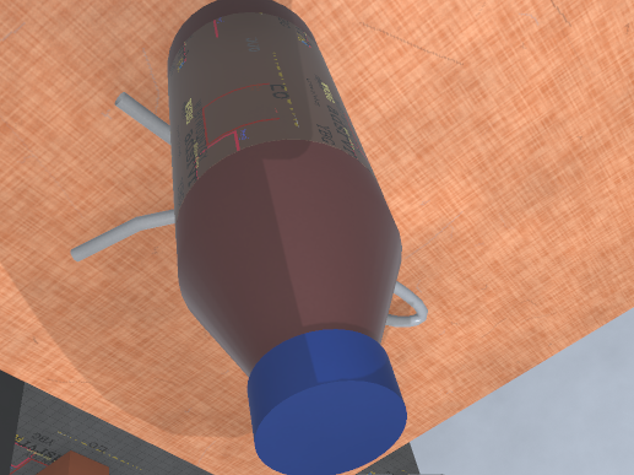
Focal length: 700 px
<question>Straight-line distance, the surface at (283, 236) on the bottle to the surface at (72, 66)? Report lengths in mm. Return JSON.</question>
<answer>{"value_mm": 134}</answer>
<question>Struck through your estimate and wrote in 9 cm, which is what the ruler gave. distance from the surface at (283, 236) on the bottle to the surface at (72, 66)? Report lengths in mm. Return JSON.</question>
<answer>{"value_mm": 90}</answer>
